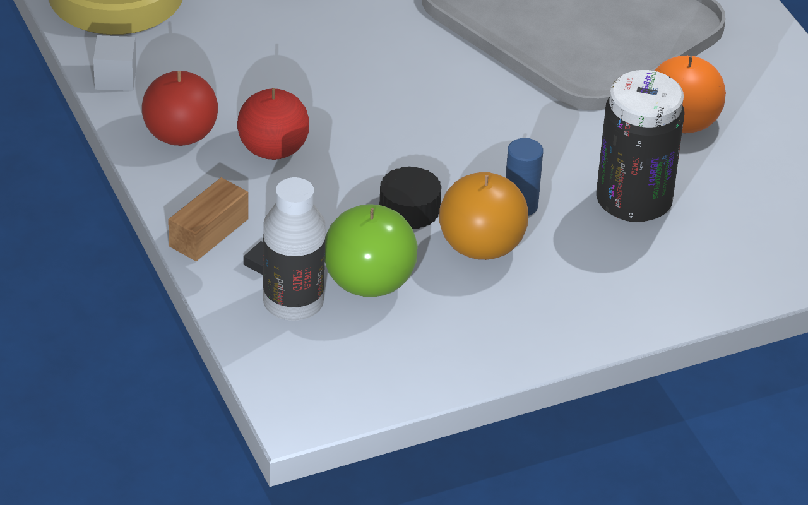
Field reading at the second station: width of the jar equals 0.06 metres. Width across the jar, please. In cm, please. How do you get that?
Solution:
Physical span = 6.0 cm (your figure)
There's nothing to calculate: the width is 6.0 cm.
